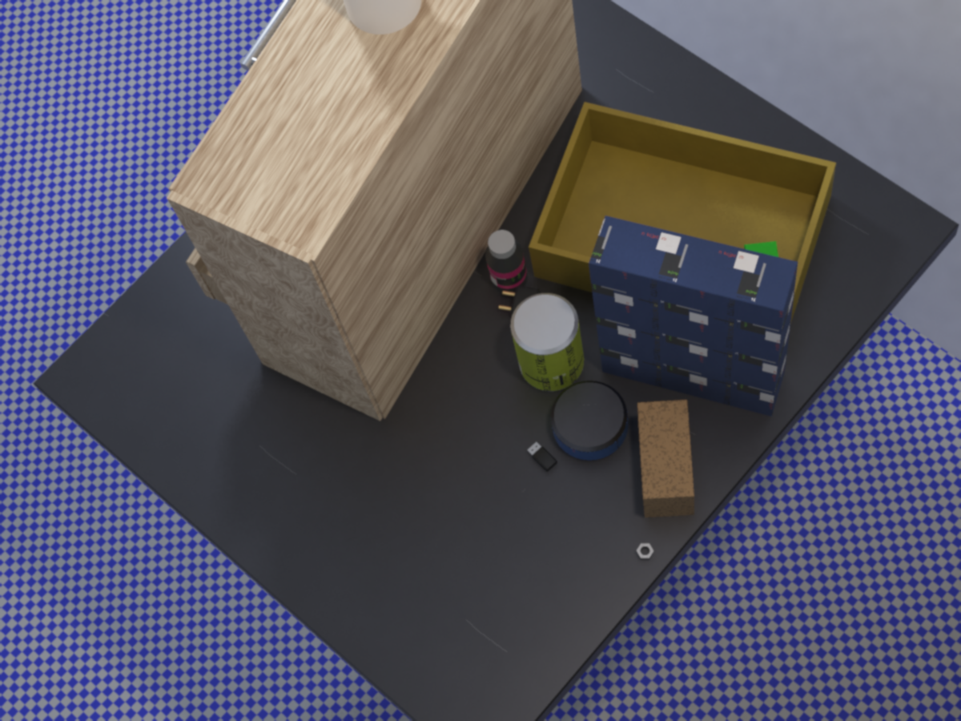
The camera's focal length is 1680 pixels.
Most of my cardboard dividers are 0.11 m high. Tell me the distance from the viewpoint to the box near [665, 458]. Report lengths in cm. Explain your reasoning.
True size ≈ 12.3 cm
Opposite edges: (662, 401), (669, 515)
Size in the image = √((669 - 662)² + (515 - 401)²) = 114 px
Depth = focal length × true size / size in the image = 1680 × 12.3 / 114 = 181.3 cm
